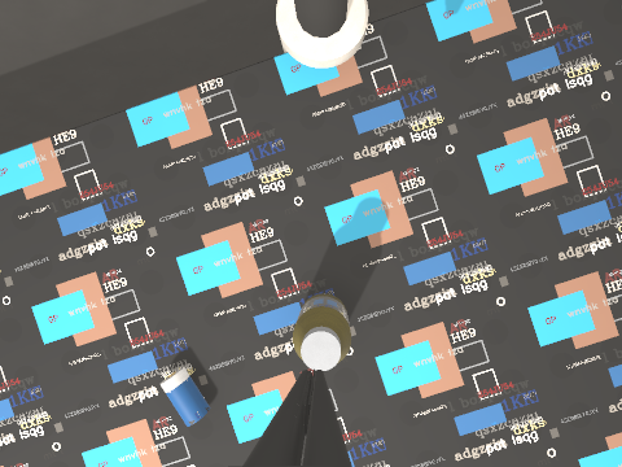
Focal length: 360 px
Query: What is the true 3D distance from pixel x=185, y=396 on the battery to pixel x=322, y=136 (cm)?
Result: 29
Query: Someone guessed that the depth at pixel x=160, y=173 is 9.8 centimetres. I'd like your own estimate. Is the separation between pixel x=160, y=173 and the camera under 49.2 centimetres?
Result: Yes.
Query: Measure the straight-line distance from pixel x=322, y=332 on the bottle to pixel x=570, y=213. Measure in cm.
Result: 28.3
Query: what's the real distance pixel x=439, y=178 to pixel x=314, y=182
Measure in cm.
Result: 12.8
